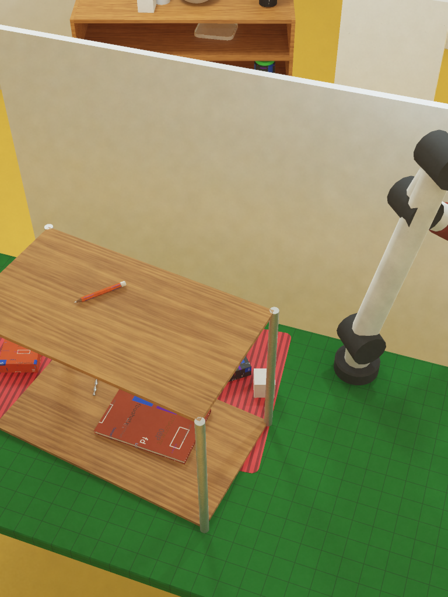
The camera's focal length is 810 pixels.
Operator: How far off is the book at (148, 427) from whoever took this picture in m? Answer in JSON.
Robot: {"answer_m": 1.56}
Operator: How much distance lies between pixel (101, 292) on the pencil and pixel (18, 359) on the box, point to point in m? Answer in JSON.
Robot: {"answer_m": 0.38}
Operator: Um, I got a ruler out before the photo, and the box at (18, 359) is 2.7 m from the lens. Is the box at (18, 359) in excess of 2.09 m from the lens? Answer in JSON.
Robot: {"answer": true}
